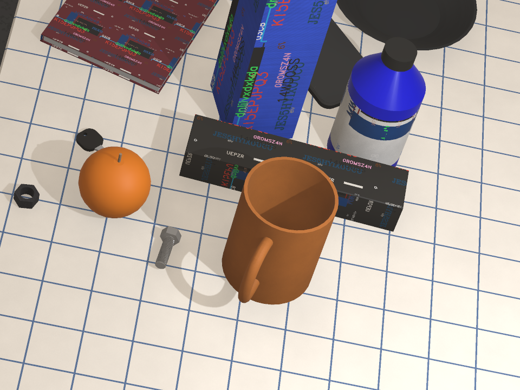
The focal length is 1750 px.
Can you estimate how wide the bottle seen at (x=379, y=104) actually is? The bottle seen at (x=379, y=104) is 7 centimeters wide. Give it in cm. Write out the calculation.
True span ≈ 7.0 cm (given)
There's nothing to calculate: the width is 7.0 cm.
